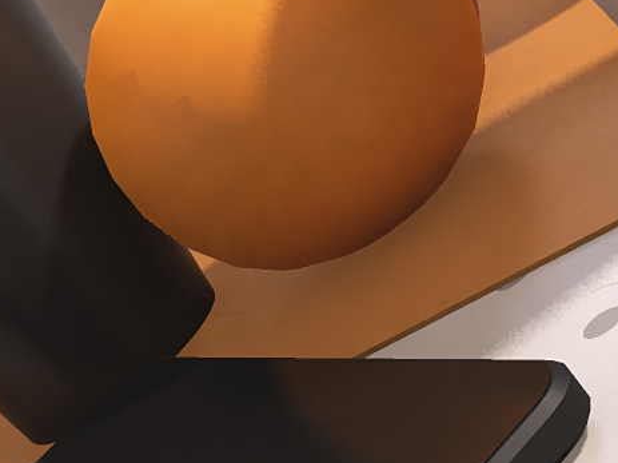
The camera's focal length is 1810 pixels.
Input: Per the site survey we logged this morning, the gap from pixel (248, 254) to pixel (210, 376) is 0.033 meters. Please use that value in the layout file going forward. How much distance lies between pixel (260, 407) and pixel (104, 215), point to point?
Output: 0.111 meters
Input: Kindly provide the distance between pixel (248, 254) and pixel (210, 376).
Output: 0.033 meters
